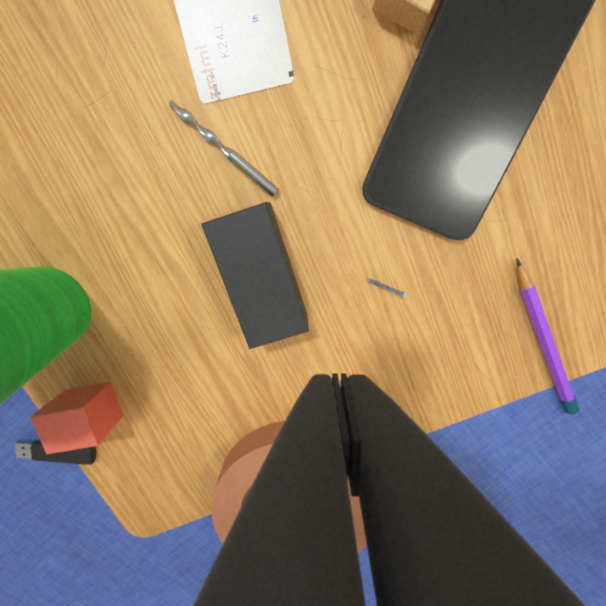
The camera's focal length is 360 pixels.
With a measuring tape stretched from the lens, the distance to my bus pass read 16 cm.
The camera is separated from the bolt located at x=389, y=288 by 23 cm.
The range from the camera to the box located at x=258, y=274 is 19 cm.
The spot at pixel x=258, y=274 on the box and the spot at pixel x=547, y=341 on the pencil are 19 cm apart.
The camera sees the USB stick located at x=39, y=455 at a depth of 25 cm.
